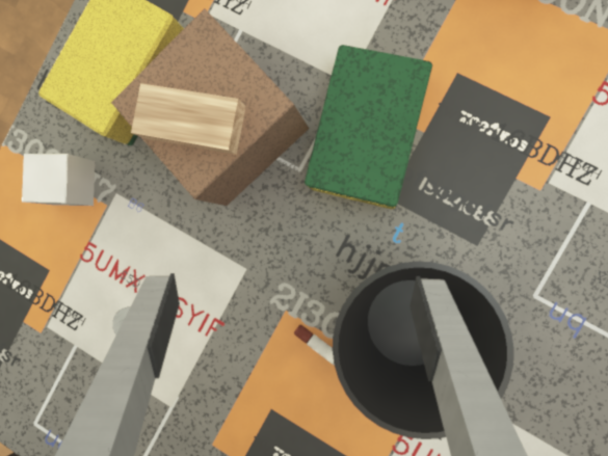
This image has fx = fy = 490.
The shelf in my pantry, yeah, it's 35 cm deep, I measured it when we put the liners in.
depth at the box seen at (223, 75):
27.5 cm
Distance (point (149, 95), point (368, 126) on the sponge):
12.6 cm
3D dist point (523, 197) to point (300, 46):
17.6 cm
